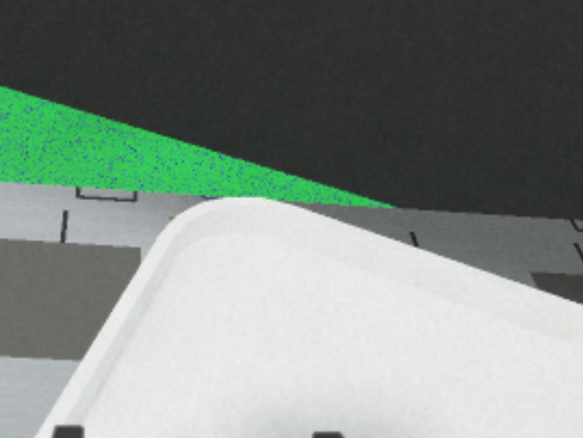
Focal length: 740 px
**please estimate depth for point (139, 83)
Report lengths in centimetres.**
approximately 73.2 cm

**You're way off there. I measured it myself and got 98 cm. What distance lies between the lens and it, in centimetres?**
98 cm

